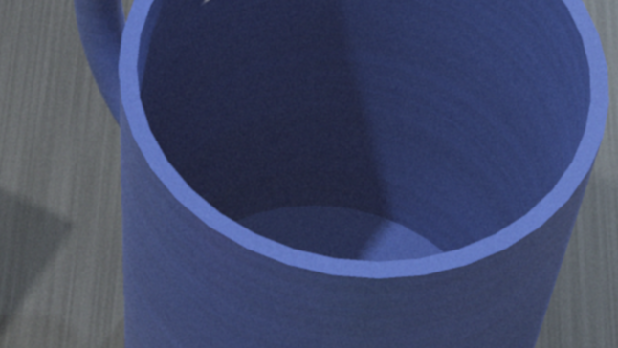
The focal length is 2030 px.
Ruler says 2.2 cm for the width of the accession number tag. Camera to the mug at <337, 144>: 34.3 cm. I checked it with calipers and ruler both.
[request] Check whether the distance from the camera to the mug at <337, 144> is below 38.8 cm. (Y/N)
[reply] Y
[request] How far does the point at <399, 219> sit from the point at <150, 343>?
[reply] 7 cm
